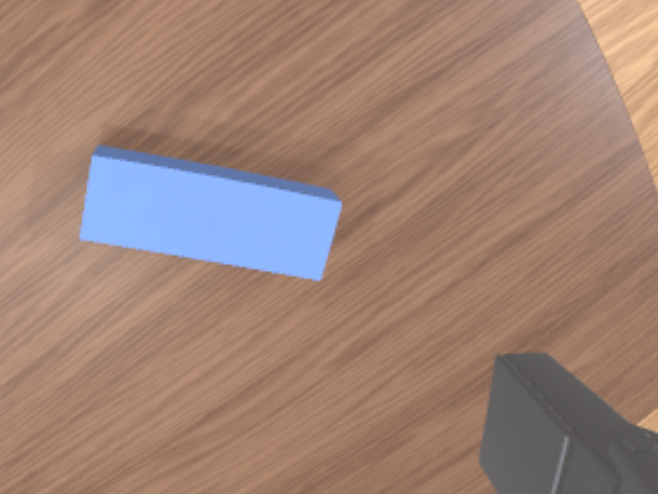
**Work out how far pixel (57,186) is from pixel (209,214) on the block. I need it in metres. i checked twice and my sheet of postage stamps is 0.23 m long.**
0.071 m.

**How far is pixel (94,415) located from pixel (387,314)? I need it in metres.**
0.159 m.

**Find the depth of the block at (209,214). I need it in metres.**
0.272 m.

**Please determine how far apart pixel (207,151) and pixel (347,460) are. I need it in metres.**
0.19 m.

